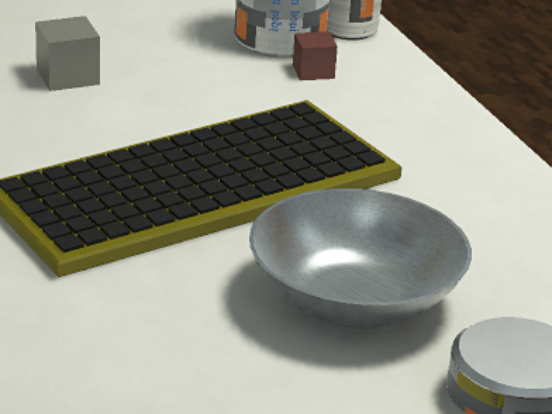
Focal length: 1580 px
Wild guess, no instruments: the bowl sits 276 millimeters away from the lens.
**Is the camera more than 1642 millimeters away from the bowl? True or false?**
False.

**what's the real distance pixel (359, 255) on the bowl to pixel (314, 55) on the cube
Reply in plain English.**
Approximately 300 millimeters.

